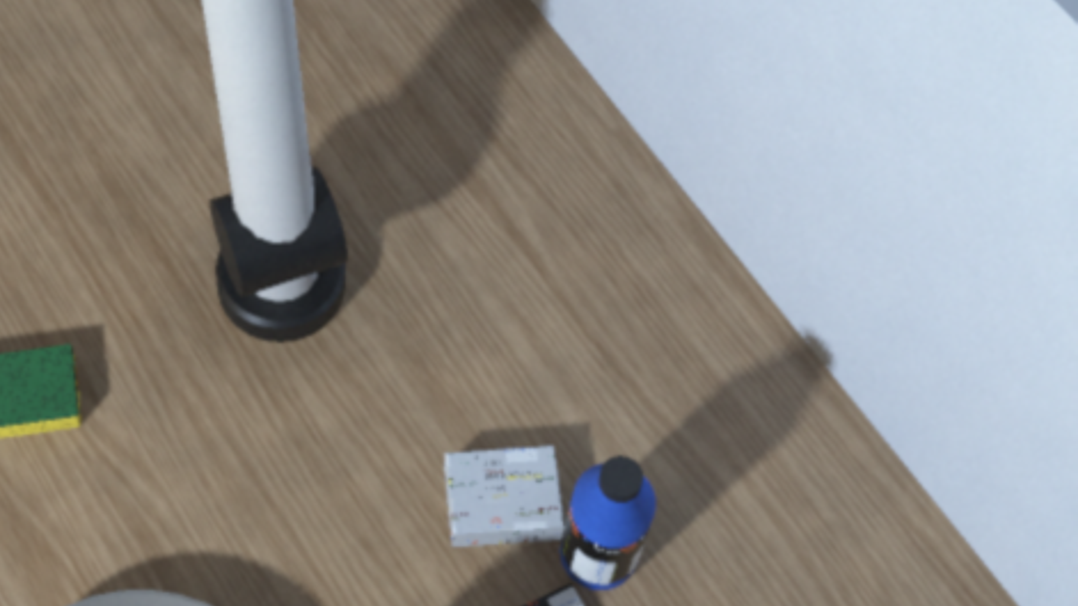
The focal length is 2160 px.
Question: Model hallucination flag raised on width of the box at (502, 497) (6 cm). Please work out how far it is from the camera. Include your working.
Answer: True size ~ 8.3 cm
Opposite edges: (449, 500), (558, 492)
Size in the image = sqrt((558 - 449)**2 + (500 - 492)**2) = 109 px
Distance from the camera = focal length * true size / size in the image = 2160 * 8.3 / 109 = 164.5 cm
